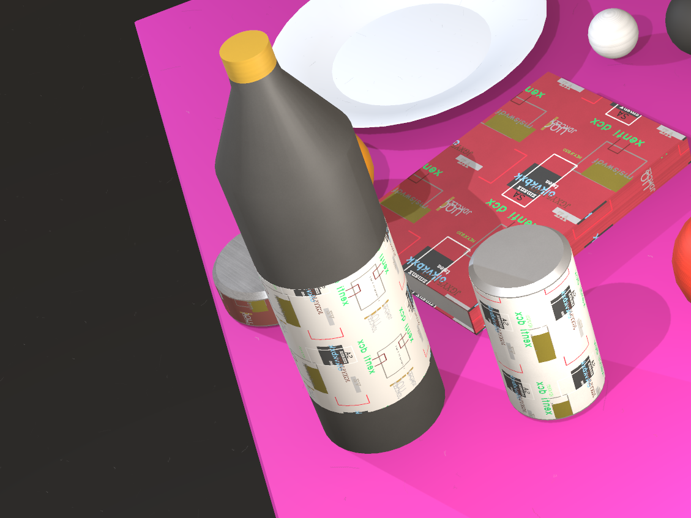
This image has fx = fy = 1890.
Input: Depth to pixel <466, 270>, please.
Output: 134.1 centimetres
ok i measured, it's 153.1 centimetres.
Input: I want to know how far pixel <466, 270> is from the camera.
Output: 153.1 centimetres
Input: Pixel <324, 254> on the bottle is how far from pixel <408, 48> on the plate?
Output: 55.1 centimetres
